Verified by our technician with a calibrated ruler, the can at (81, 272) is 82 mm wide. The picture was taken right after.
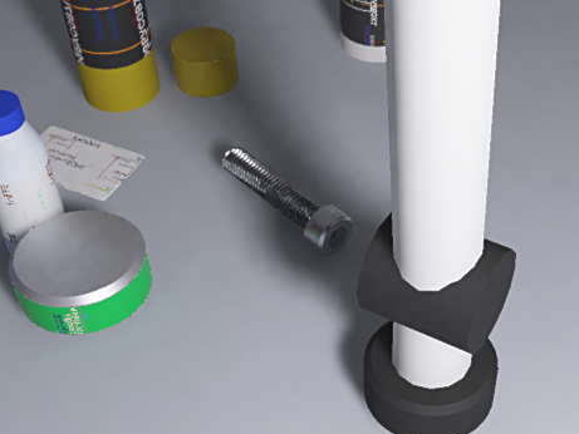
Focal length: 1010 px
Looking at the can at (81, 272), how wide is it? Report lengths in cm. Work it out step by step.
Real span ~ 8.2 cm (from the question)
There's nothing to calculate: the width is 8.2 cm.
